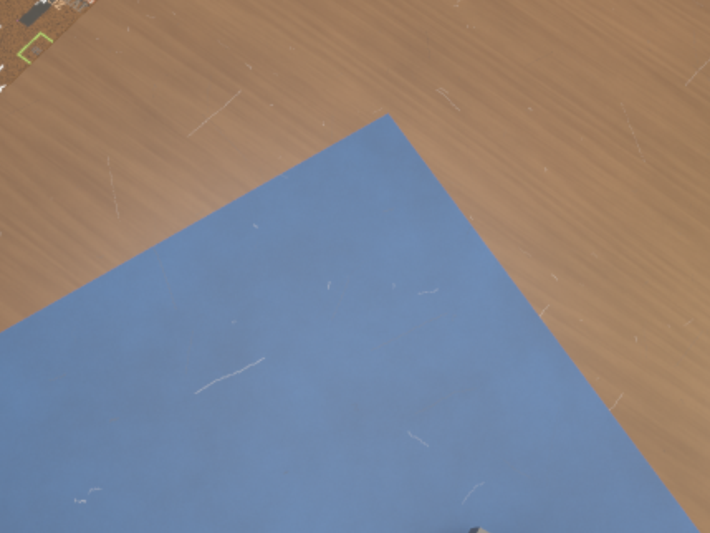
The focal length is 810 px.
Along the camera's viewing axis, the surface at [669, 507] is 383 millimetres out.
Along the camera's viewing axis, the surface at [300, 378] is 392 millimetres out.
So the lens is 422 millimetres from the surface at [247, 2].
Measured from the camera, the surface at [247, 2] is 422 millimetres away.
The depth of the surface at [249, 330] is 366 millimetres.
